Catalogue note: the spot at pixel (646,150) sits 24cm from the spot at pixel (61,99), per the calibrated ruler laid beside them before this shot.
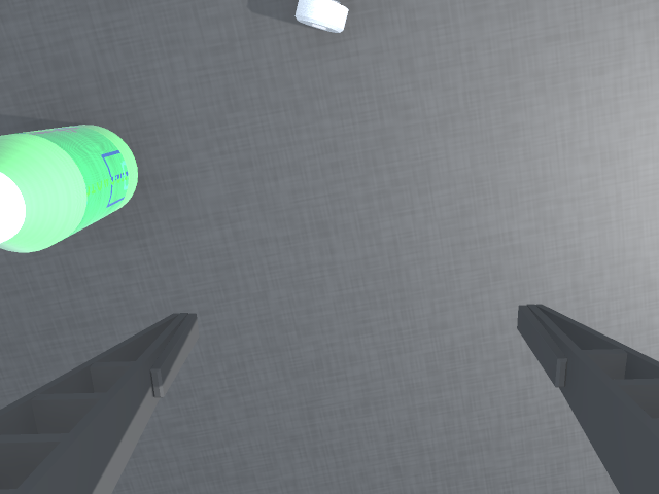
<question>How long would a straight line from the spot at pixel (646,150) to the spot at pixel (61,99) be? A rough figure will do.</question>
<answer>24cm</answer>
